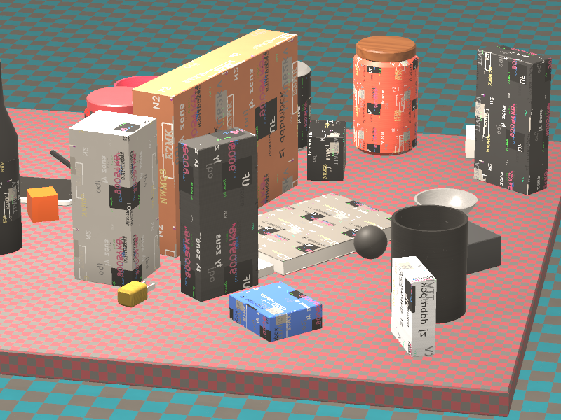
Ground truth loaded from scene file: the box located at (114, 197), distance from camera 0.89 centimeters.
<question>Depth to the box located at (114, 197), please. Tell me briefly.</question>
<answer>It looks closer to 262 centimeters, so I'd double-check that 0.89 centimeters.</answer>
